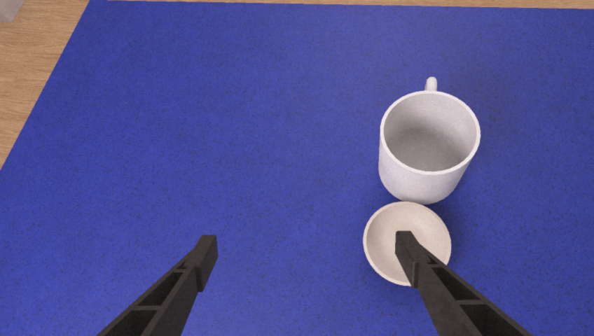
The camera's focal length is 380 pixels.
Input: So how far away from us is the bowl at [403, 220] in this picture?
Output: 406 millimeters
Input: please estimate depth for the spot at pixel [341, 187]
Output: 439 millimeters
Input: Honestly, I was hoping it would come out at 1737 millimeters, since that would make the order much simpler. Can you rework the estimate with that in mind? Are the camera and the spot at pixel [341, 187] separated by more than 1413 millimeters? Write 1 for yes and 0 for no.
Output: 0
